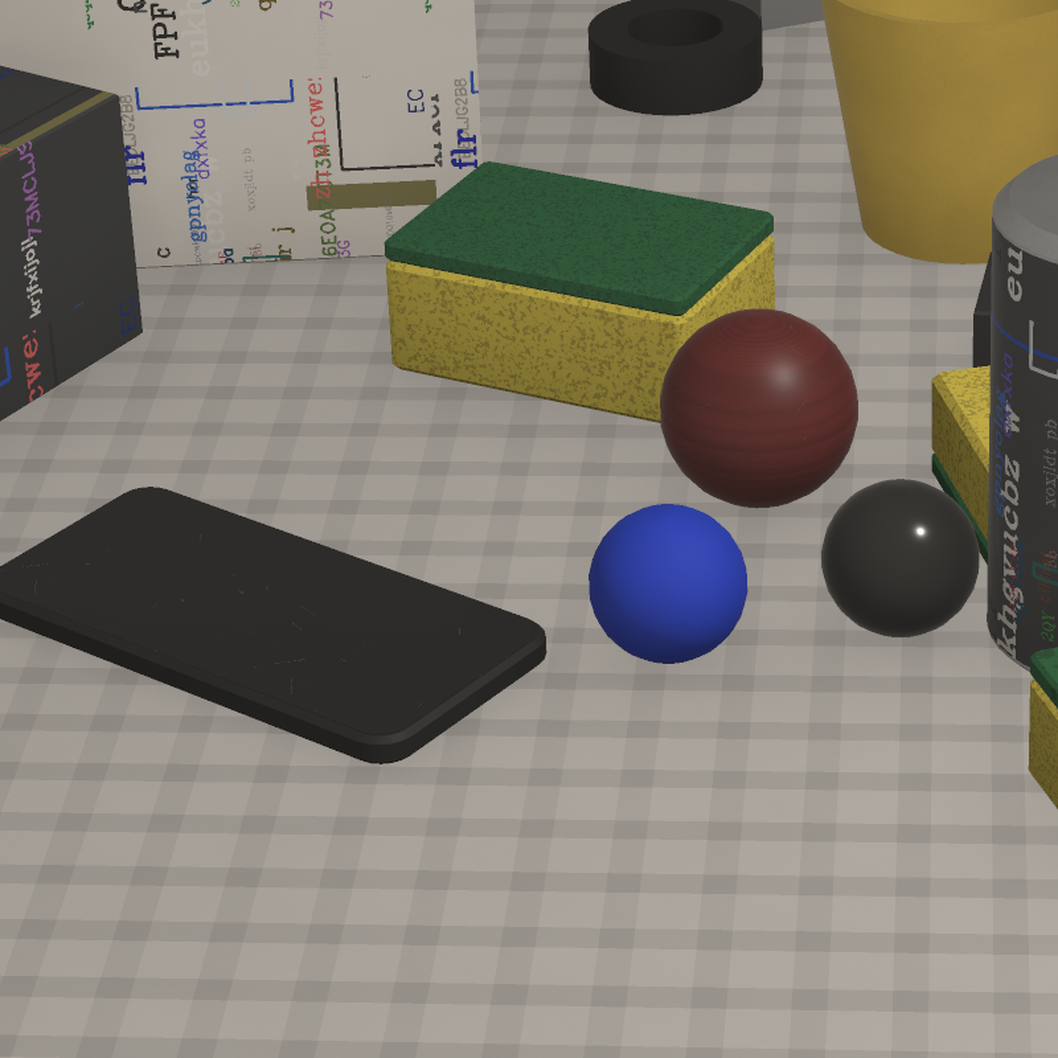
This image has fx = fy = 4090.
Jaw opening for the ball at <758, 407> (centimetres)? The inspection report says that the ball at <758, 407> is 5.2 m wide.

About 5.2 cm, going by the photo. Is 5.2 m a typo?

